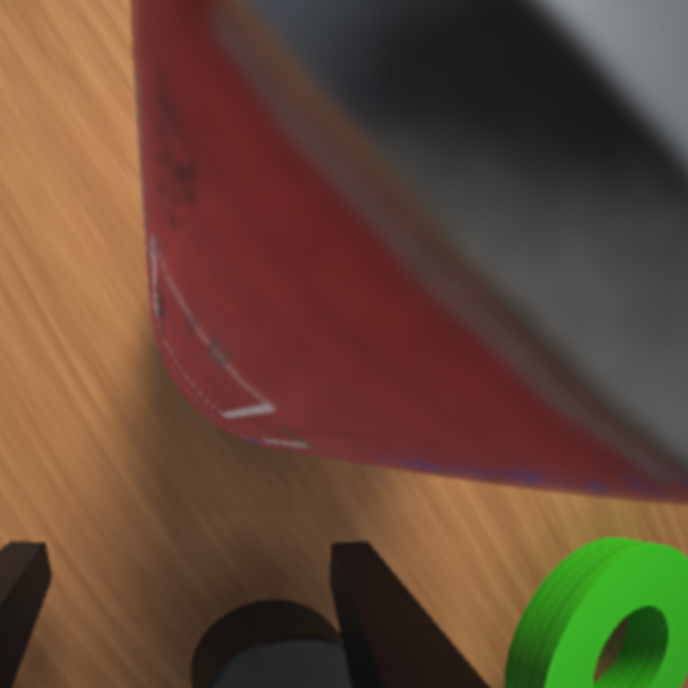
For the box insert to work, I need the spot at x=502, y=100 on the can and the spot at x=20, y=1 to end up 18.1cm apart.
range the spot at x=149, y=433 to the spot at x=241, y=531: 3.1cm
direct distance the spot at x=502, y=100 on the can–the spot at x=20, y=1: 17.4cm
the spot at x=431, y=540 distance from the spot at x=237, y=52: 13.9cm
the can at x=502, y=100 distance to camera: 1.2cm
